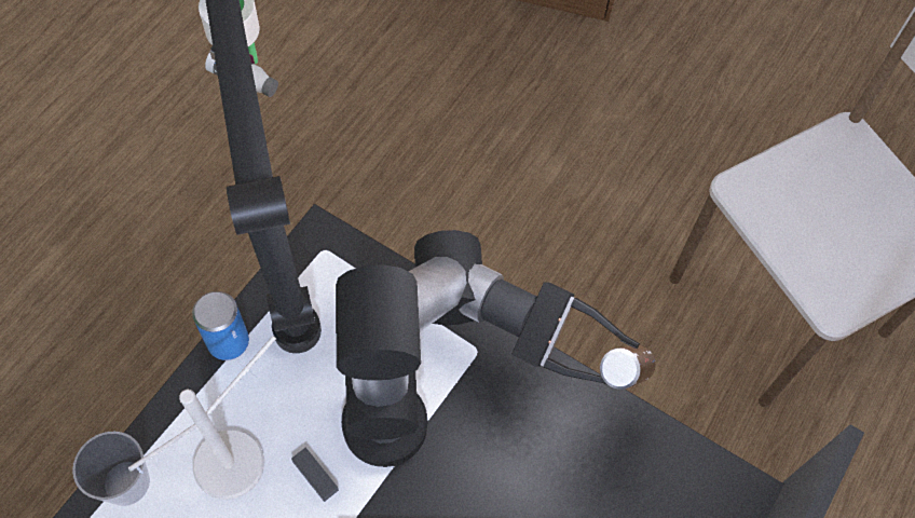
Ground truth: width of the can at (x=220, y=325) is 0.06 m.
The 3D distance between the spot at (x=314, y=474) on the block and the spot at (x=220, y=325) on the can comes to 0.25 m.
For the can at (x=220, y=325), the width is 0.06 m.
